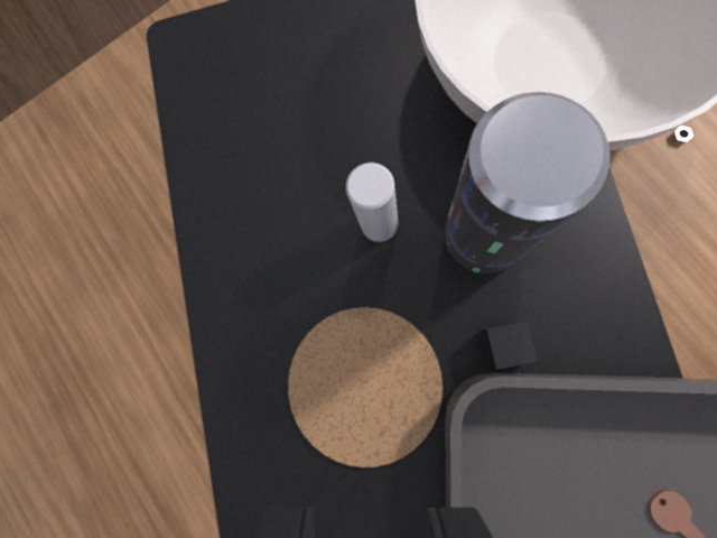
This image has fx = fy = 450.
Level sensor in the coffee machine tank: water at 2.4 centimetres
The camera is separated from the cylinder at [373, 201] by 23 centimetres.
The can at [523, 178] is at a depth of 17 centimetres.
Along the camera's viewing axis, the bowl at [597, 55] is 31 centimetres out.
